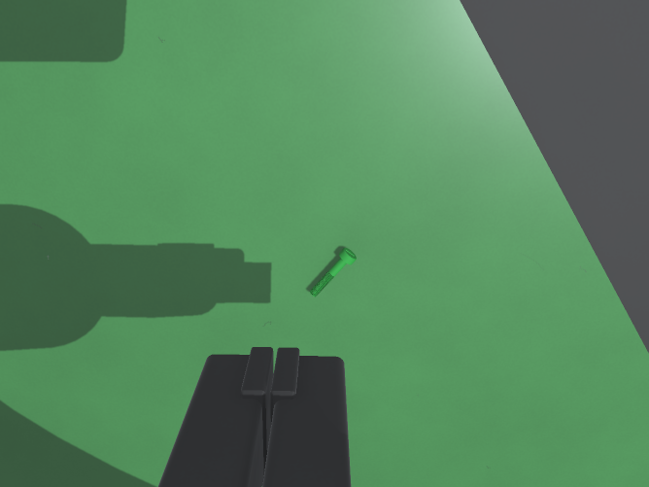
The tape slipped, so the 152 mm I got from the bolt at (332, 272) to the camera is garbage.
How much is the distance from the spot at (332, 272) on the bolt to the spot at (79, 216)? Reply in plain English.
85 mm
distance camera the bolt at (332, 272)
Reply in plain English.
It's roughly 183 mm from the lens.
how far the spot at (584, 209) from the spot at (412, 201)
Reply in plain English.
Somewhere around 55 mm.
